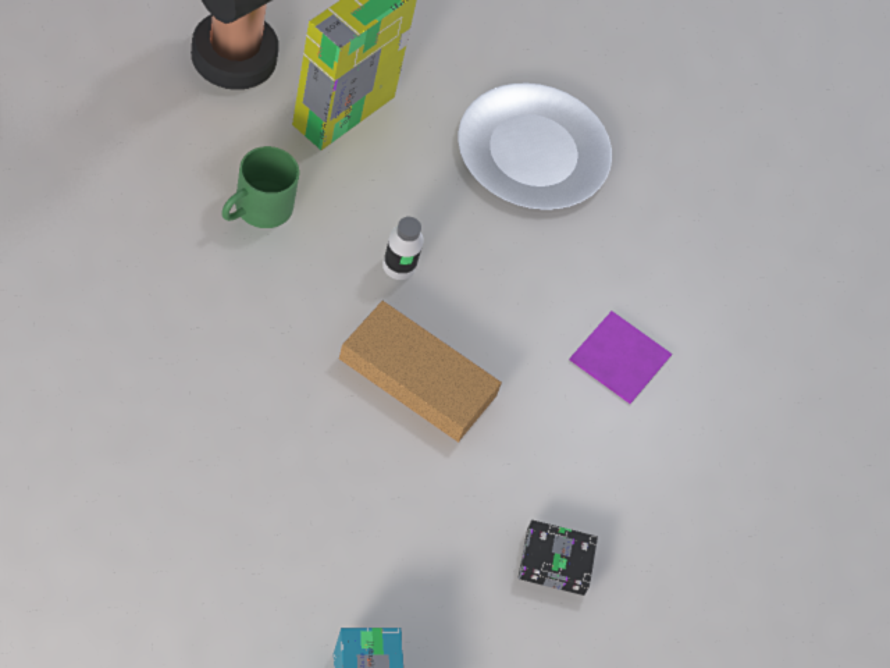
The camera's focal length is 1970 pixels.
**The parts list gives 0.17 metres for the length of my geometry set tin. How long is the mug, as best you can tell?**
0.11 metres

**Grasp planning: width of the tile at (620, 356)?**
0.1 metres

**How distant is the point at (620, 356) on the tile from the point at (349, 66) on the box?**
0.51 metres

